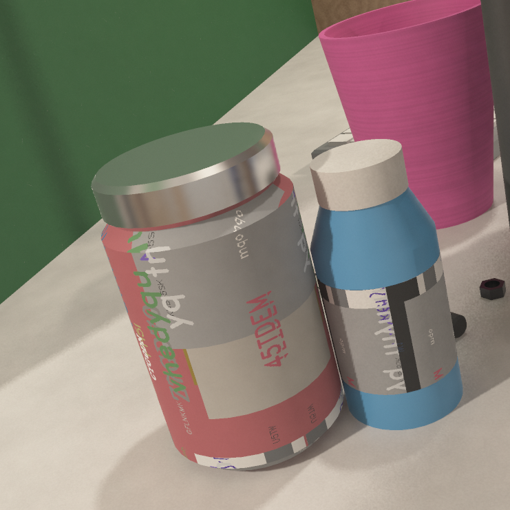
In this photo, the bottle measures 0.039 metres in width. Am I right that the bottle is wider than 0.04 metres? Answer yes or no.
no
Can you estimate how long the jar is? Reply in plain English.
It's 0.113 metres long.
